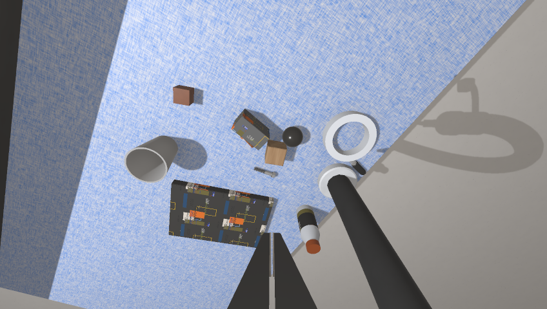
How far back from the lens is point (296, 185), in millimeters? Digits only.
518
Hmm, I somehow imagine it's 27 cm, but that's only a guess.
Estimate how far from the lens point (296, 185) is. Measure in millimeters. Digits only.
518
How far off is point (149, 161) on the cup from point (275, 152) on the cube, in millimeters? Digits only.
260
